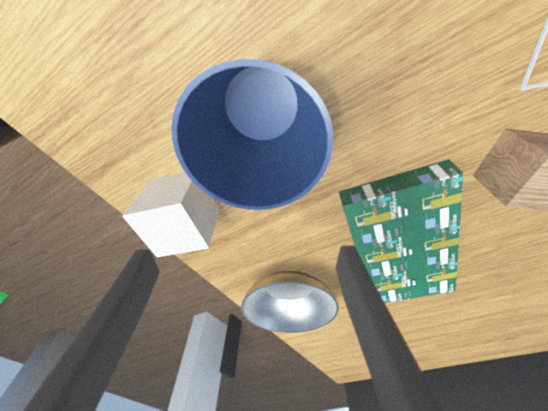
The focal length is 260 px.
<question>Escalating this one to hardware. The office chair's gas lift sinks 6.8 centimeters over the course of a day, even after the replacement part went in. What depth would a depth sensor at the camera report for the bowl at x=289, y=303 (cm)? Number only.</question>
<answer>37.8</answer>
